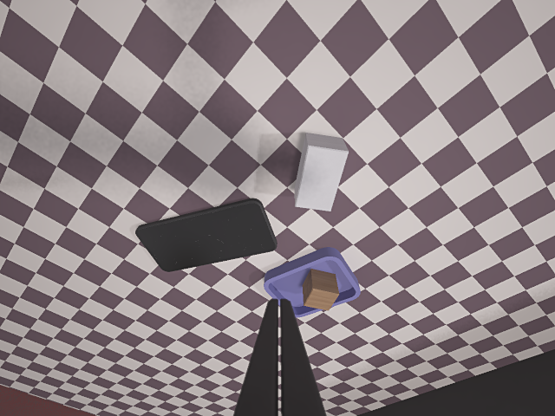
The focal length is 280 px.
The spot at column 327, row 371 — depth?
0.488 meters
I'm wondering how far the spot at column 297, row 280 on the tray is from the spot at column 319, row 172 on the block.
0.173 meters
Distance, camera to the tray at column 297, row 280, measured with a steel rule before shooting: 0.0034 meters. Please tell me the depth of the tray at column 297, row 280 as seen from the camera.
I think there's been a mix-up: it looks like 0.355 meters, not 0.0034 meters.
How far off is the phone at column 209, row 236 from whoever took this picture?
0.311 meters
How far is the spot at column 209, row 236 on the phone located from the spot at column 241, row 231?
0.037 meters
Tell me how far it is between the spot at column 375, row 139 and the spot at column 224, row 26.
0.155 meters
